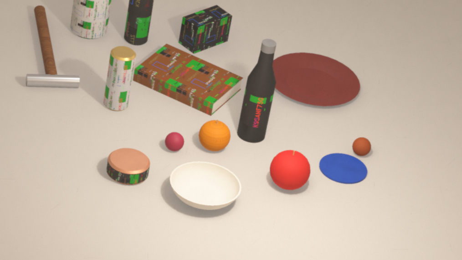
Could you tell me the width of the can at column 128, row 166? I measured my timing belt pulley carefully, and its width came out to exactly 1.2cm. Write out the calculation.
Distance from the camera ≈ 387.4 cm
Edge pixels: (107, 163), (148, 169)
Size in the image = √((148 − 107)² + (169 − 163)²) = 41 px
Focal length ≈ 1940 px
Physical size = distance from the camera × size in the image ÷ focal length = 387.4 × 41 ÷ 1940 = 8.2 cm
